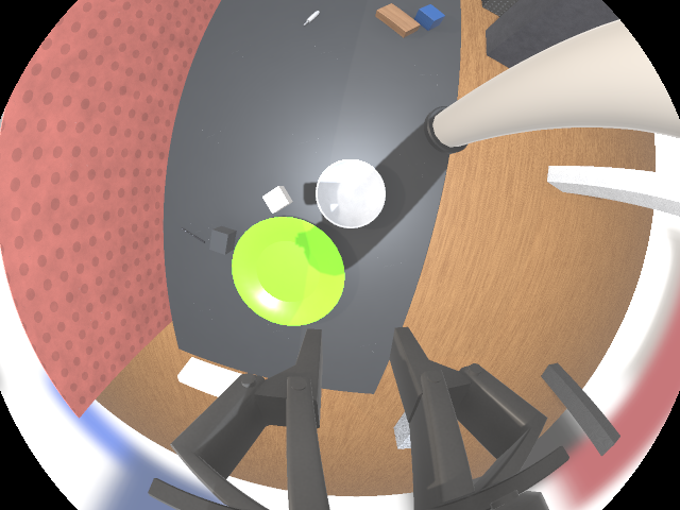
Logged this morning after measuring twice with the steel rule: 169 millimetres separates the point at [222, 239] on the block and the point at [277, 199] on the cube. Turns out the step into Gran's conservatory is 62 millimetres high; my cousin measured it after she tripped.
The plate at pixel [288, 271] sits 559 millimetres from the camera.
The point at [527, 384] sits 1926 millimetres from the camera.
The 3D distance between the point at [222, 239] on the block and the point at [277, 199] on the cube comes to 169 millimetres.
